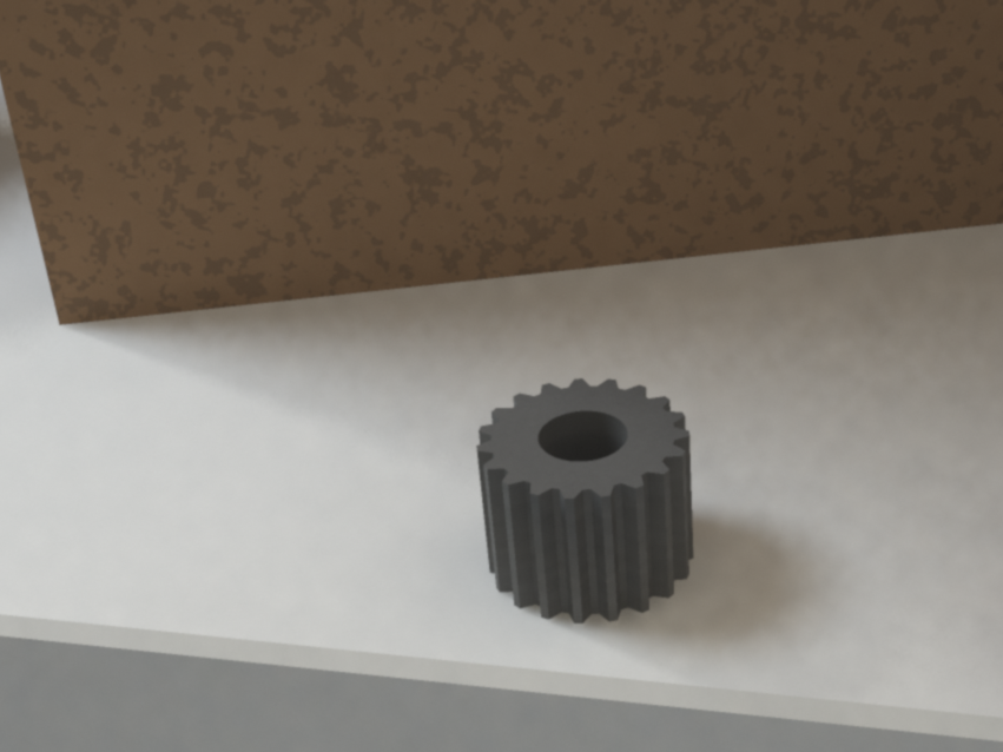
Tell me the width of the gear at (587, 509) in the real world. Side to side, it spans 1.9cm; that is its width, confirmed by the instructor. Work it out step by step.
Physical span = 1.9 cm (your figure)
No estimate is needed, so the answer is 1.9 cm.
